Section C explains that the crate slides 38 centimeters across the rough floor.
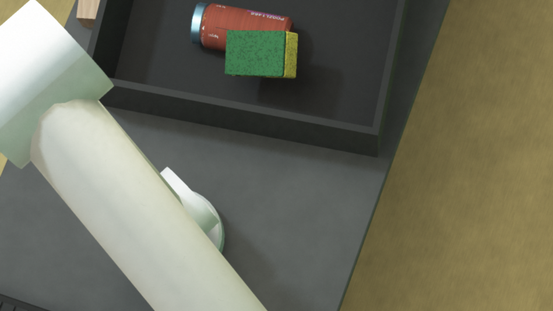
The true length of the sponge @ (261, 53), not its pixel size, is 10 centimeters.
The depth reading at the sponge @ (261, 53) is 149 centimeters.
